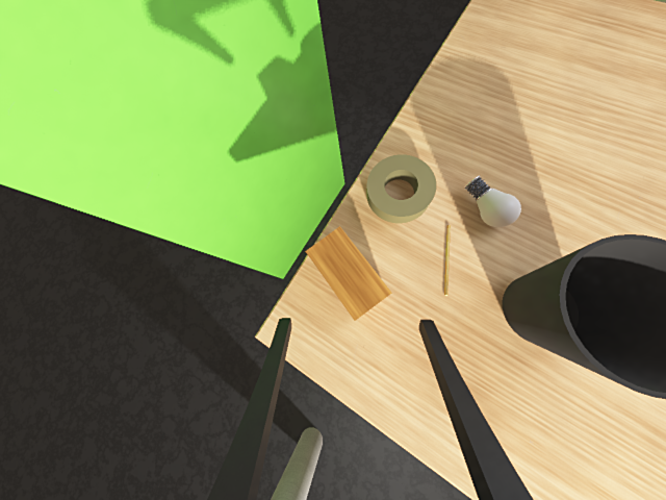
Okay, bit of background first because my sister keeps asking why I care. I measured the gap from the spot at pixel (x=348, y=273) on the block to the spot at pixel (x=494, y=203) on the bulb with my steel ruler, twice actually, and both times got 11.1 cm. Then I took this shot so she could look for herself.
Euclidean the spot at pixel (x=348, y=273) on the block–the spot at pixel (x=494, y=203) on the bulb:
11.1 cm
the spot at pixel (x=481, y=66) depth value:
21.3 cm
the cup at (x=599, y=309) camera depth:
14.6 cm
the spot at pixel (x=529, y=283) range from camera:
13.8 cm
